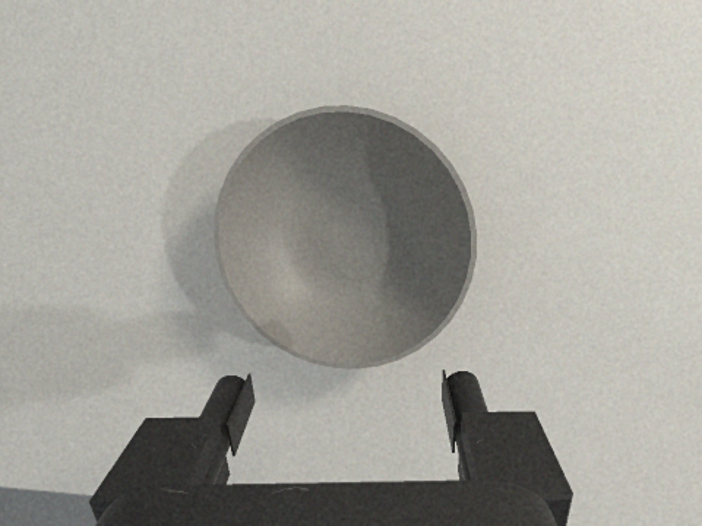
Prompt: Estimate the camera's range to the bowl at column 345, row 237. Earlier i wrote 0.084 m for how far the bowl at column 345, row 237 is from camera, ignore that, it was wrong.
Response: 0.271 m

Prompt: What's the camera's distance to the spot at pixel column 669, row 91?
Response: 0.223 m

